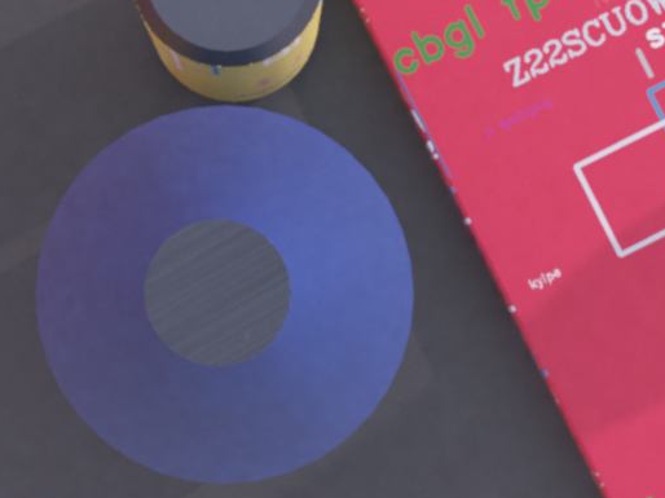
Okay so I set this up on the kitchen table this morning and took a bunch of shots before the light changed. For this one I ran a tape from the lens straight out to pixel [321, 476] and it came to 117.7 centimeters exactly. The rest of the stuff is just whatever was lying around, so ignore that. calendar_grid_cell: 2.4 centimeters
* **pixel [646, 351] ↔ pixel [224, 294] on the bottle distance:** 43.7 centimeters.
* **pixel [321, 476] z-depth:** 117.7 centimeters.
